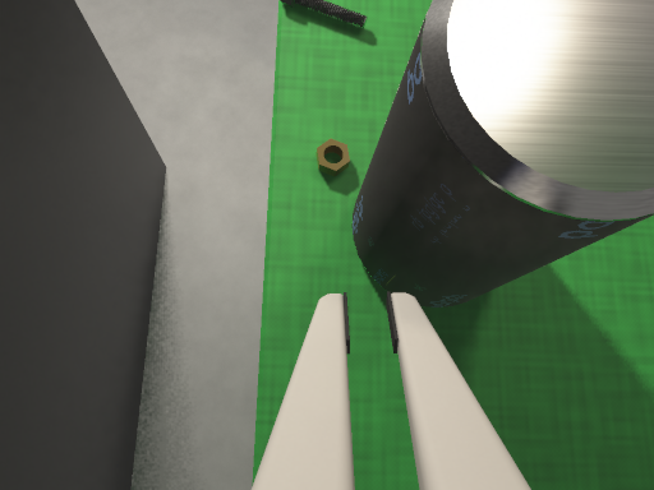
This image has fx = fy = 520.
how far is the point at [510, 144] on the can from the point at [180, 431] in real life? Approximately 844 millimetres
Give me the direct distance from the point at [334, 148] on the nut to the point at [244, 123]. Approximately 795 millimetres
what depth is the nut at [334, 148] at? Approximately 222 millimetres
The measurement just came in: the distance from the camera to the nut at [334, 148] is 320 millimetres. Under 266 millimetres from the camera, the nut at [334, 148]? No
